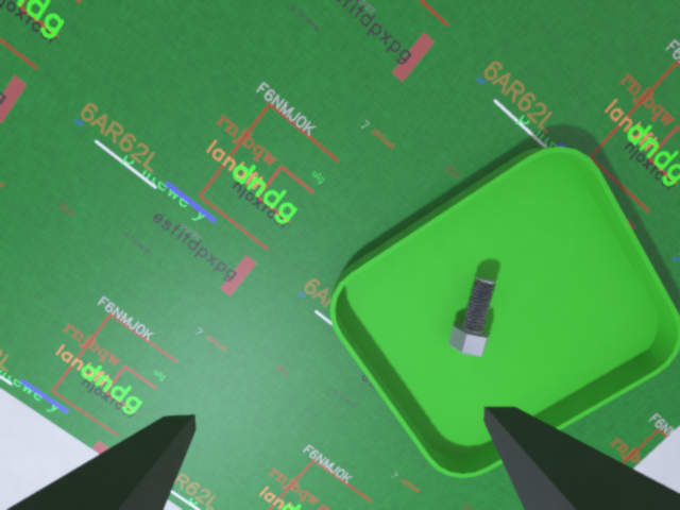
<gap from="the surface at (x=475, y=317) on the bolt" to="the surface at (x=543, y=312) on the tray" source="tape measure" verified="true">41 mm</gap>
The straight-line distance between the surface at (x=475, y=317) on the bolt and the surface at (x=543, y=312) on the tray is 41 mm.
